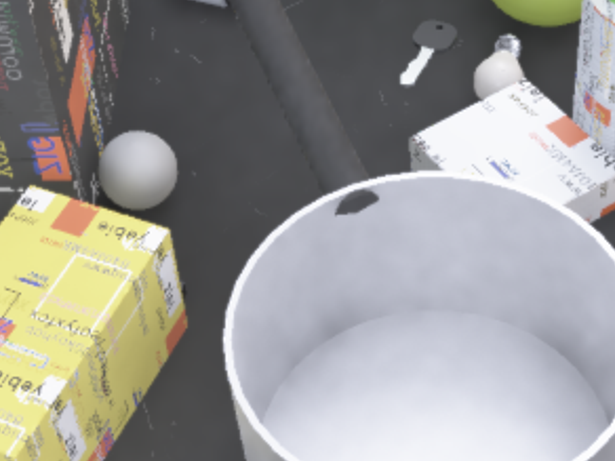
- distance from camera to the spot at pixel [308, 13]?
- 909 mm
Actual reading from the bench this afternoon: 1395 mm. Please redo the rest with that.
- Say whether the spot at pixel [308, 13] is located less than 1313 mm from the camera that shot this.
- No
